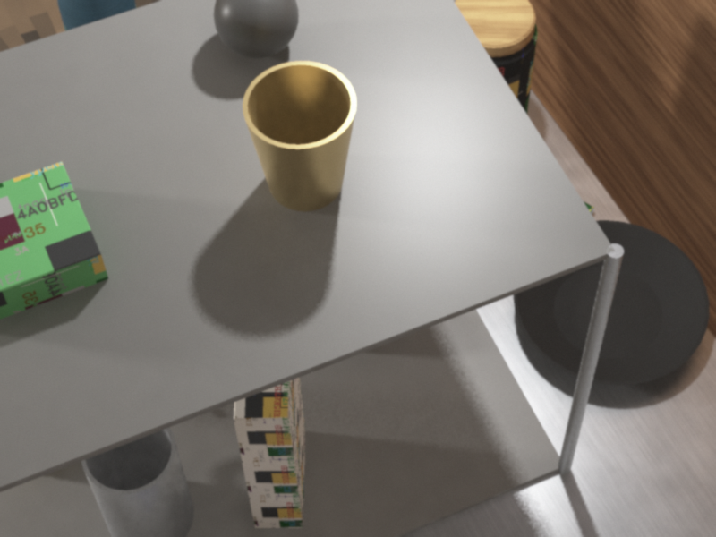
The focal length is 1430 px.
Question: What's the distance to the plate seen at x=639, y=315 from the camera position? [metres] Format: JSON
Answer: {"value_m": 1.208}

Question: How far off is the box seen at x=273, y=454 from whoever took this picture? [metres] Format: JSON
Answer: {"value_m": 0.997}

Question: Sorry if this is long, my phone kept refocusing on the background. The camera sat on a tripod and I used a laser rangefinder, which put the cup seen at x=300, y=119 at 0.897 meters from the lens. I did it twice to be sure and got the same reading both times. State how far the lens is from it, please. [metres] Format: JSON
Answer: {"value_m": 0.897}

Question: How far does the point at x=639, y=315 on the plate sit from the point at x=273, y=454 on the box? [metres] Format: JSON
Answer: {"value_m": 0.376}

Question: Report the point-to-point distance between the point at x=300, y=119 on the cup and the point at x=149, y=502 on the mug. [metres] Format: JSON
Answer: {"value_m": 0.31}

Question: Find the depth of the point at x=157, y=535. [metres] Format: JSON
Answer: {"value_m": 1.068}

